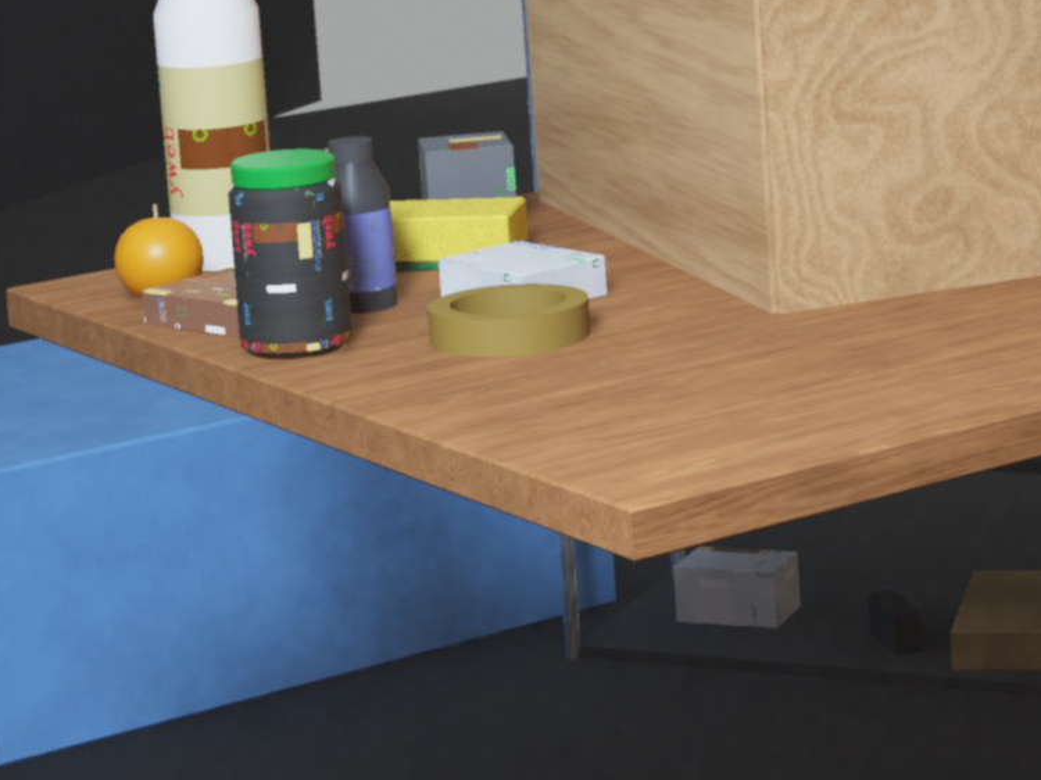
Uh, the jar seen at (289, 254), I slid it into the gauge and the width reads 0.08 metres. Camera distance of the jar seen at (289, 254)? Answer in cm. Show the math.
Actual size = 8.0 cm (your figure)
Opposite edges: (234, 259), (345, 250)
Size in the image = sqrt((345 - 234)**2 + (259 - 250)**2) = 111 px
Focal length ~ 3420 px
Distance = focal length * actual size / size in the image = 3420 * 8.0 / 111 = 246.5 cm
